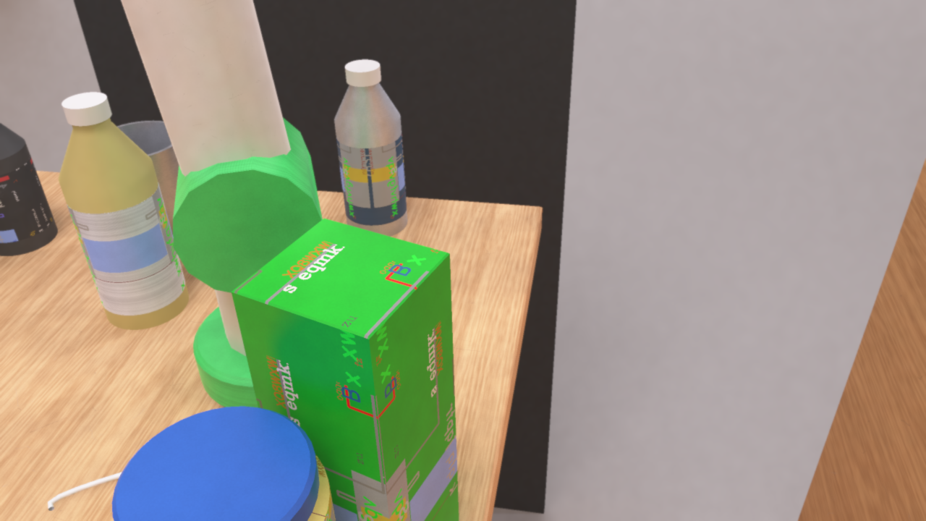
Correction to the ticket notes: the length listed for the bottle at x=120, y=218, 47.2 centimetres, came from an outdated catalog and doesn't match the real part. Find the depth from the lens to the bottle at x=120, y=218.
Roughly 57.7 centimetres.

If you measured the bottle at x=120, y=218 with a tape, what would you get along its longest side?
About 18.9 centimetres.

